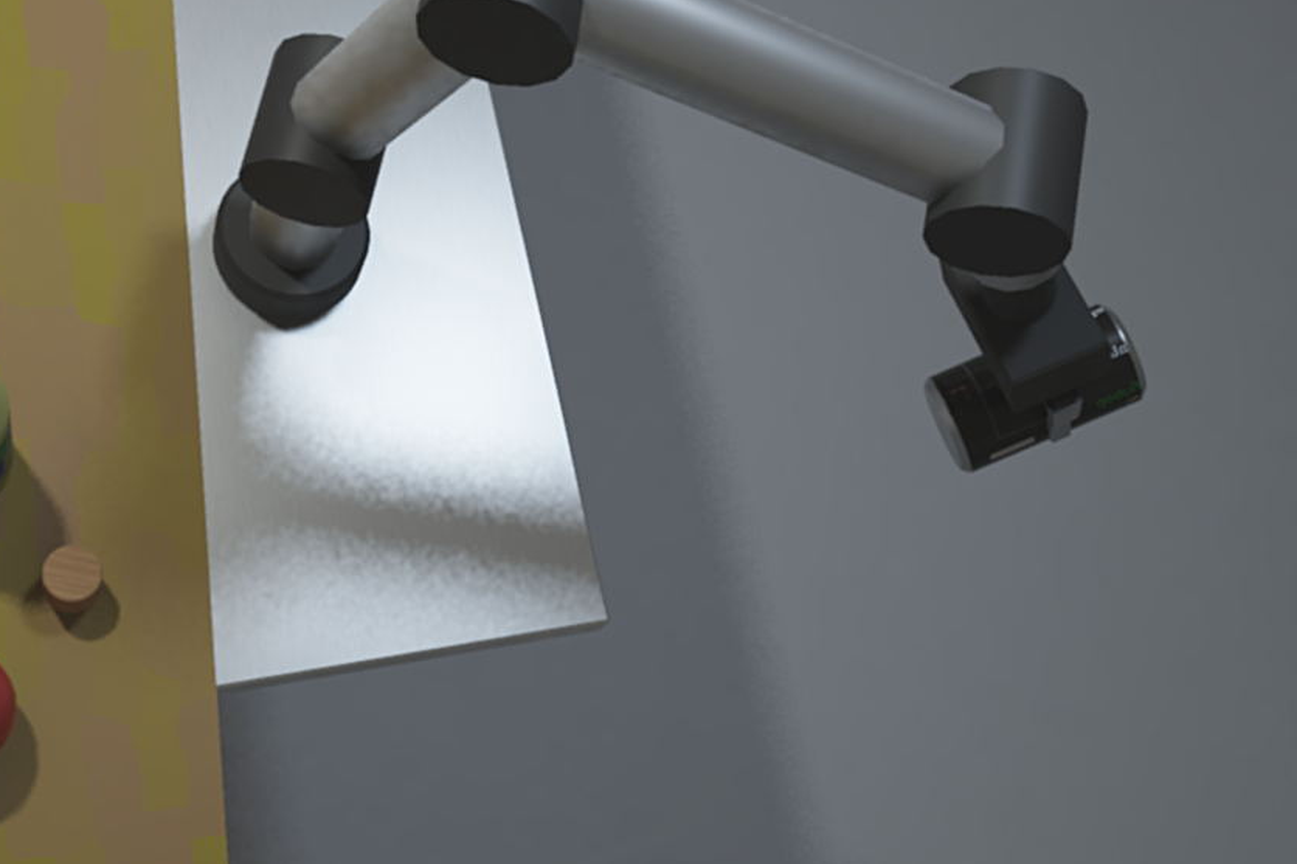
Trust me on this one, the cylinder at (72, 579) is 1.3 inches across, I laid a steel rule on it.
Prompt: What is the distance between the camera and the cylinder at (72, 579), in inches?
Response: 41.8 inches.

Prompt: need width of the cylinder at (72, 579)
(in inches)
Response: 1.3 inches.

